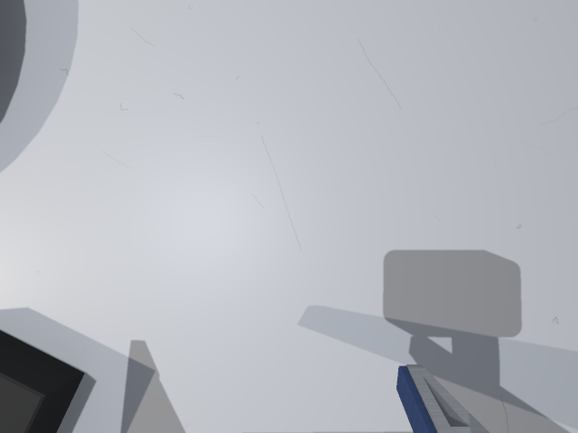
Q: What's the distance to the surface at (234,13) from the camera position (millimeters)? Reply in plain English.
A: The depth of the surface at (234,13) is 156 mm.
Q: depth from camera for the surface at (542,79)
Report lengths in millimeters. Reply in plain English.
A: Seen from the camera, the surface at (542,79) lies at a depth of 146 mm.
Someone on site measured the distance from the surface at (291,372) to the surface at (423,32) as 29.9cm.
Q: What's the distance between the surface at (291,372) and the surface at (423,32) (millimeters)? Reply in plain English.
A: A string stretched from the surface at (291,372) to the surface at (423,32) would measure 299 mm.
